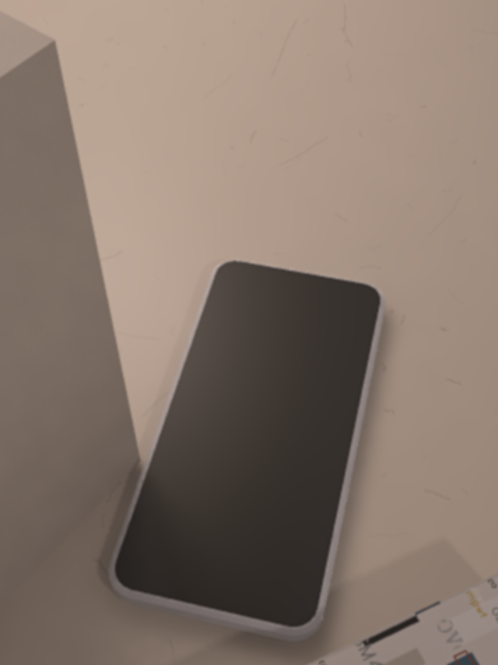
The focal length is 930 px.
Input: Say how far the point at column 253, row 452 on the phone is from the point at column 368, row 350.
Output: 2.4 inches
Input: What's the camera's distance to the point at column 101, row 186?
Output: 15.9 inches
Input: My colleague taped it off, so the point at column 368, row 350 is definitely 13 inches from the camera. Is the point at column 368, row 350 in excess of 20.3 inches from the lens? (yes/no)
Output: no
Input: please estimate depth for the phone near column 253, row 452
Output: 12 inches
